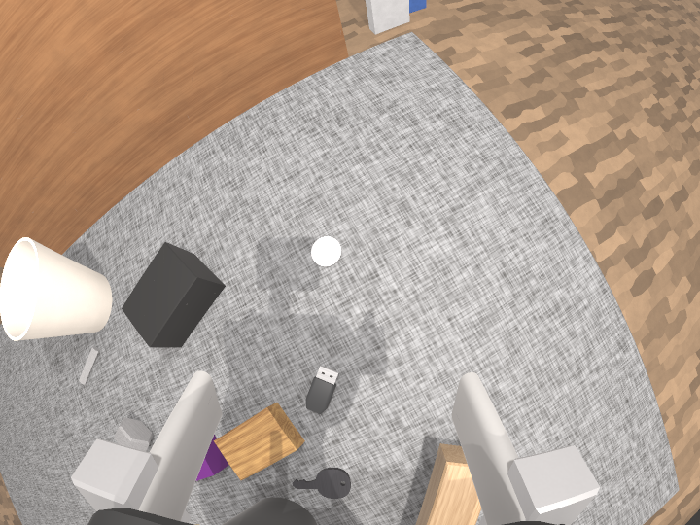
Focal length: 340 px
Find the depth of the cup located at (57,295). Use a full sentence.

In camera coordinates, the cup located at (57,295) has a depth of 0.199 m.

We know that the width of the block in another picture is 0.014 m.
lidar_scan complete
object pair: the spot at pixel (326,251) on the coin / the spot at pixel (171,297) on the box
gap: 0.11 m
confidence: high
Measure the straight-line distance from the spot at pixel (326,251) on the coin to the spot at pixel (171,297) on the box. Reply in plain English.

Straight-line distance, the spot at pixel (326,251) on the coin to the spot at pixel (171,297) on the box: 0.11 m.

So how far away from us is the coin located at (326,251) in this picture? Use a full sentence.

The range from the camera to the coin located at (326,251) is 0.229 m.

